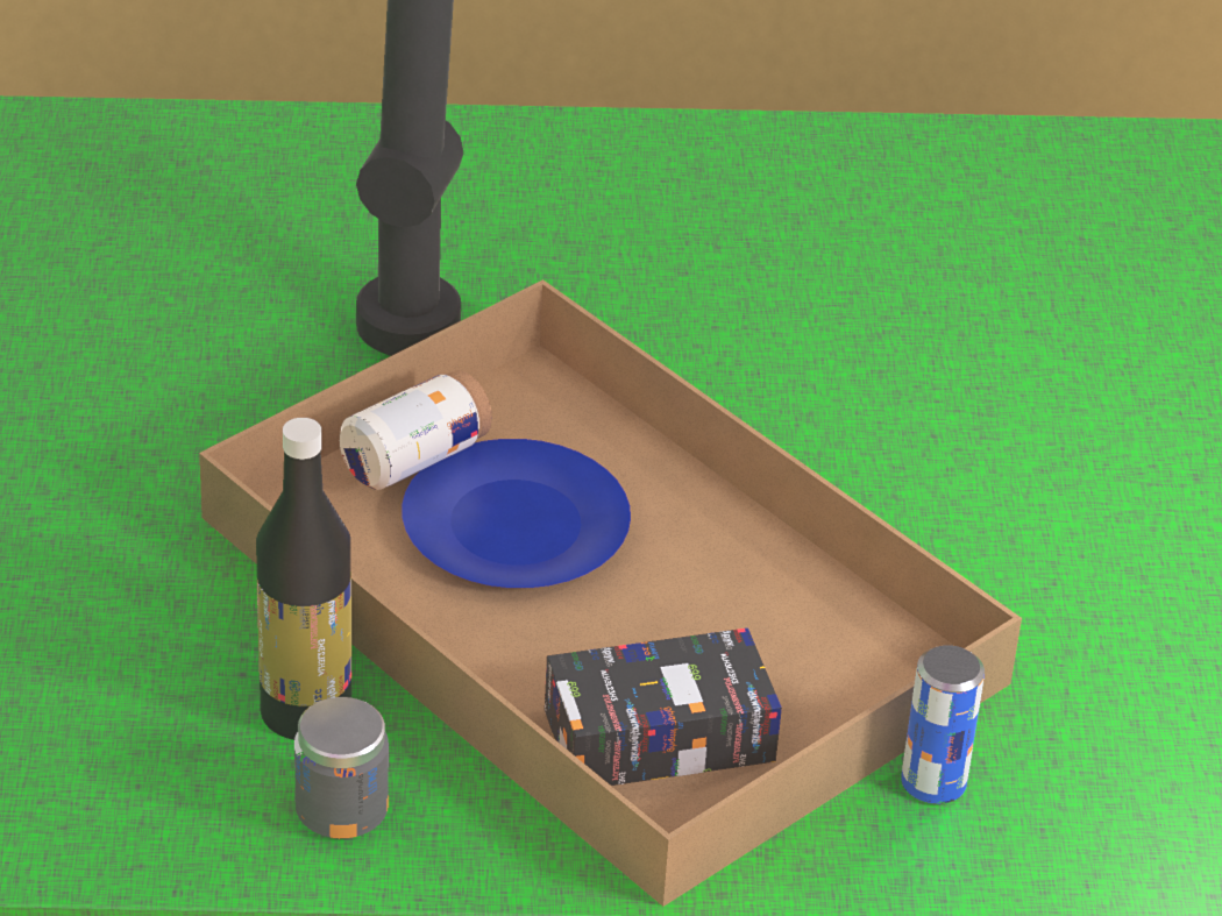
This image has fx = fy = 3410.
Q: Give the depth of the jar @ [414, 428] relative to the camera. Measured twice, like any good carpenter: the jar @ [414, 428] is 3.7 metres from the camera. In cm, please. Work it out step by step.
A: Distance from the camera = 370.0 cm (as stated)
No estimate is needed, so the answer is 370.0 cm.
